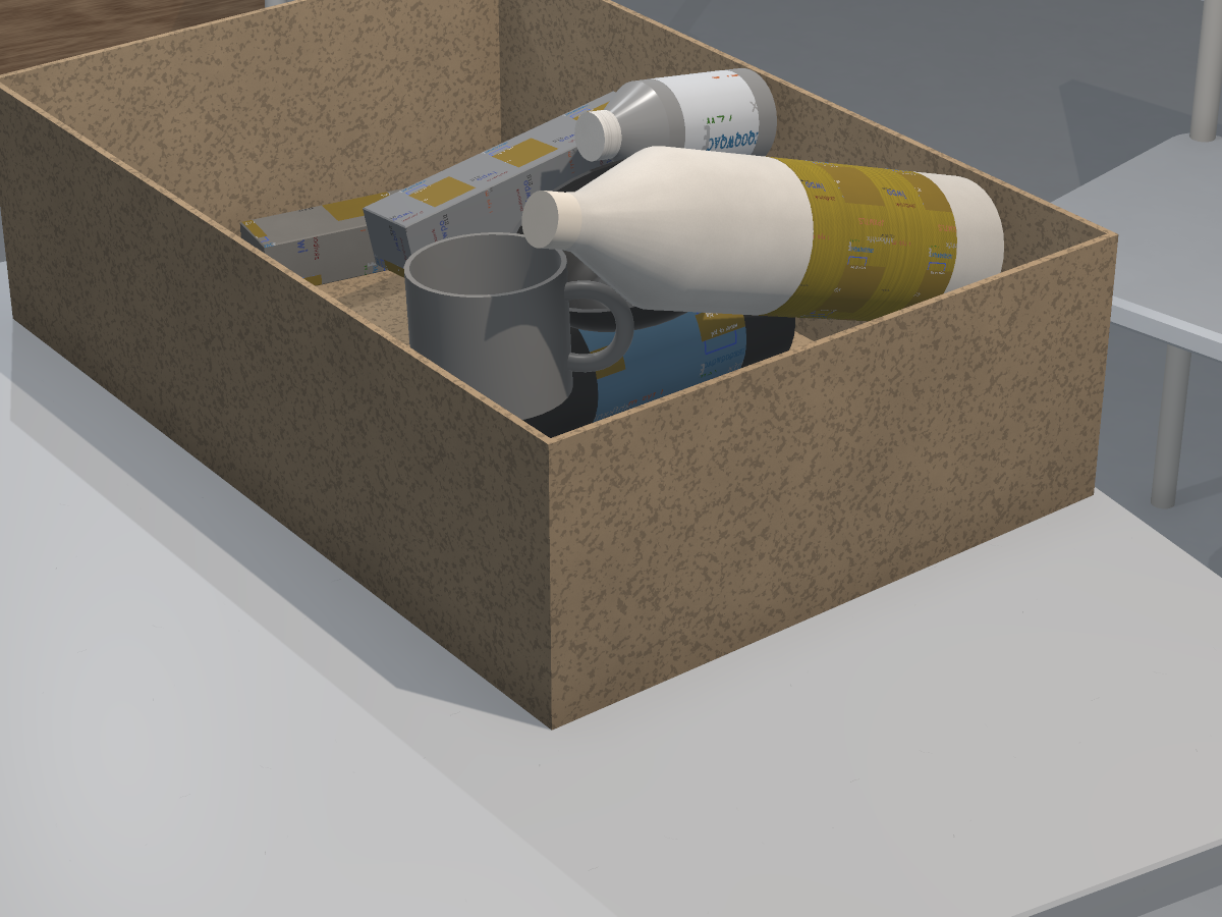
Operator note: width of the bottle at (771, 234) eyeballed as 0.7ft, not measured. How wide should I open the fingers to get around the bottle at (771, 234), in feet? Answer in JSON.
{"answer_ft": 0.3}
